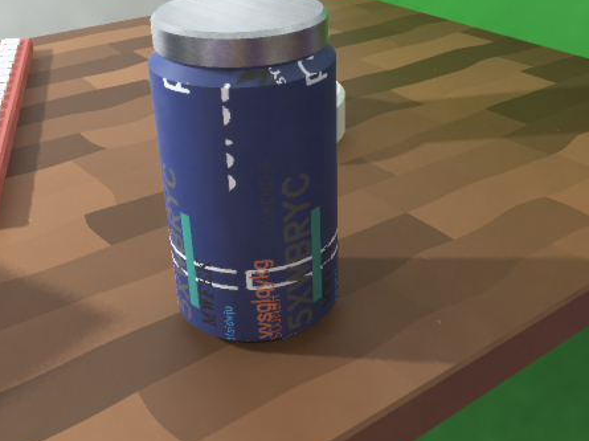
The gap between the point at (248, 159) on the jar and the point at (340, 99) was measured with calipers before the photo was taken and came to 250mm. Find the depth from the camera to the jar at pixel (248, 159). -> 310mm
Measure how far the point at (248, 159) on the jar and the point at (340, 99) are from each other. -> 250mm
